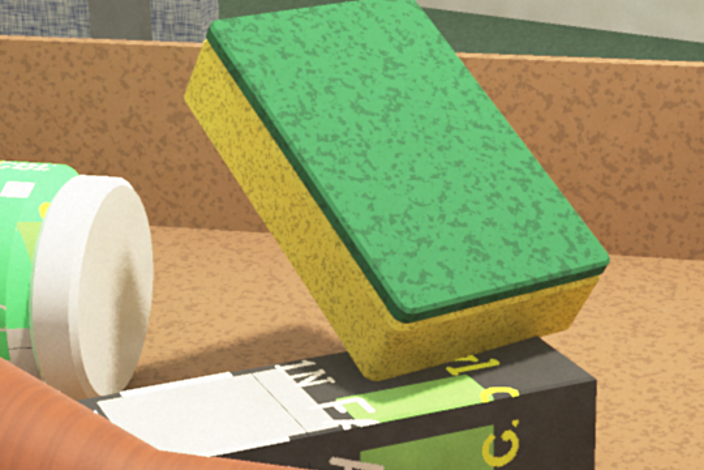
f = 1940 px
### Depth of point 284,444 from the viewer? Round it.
48 cm

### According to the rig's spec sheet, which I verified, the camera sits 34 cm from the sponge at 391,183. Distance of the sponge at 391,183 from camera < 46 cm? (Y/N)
Y

